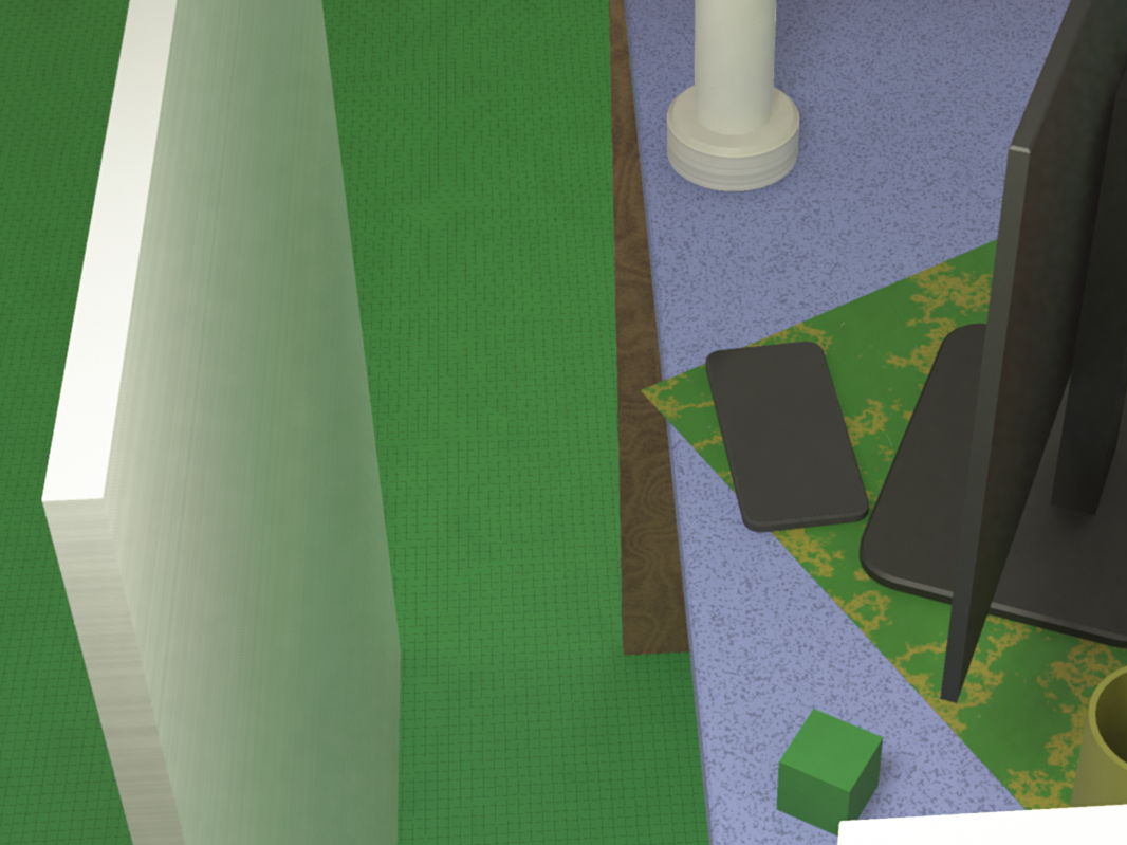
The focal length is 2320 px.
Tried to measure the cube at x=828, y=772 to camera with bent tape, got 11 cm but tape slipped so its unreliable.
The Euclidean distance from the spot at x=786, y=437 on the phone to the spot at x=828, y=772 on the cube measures 26.1 cm.
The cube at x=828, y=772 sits 109.9 cm from the camera.
